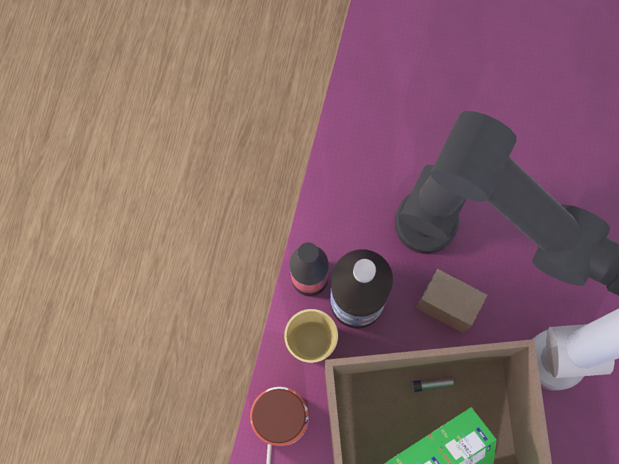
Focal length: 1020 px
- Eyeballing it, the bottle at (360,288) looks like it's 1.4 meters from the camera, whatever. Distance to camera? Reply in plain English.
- The distance between the lens and the bottle at (360,288) is 1.42 meters.
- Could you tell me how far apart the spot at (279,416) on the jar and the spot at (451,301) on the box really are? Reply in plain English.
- In the real scene, the spot at (279,416) on the jar and the spot at (451,301) on the box are separated by 0.32 meters, point to point.
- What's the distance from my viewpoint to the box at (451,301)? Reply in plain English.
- Measured from the camera, the box at (451,301) is 1.59 meters away.
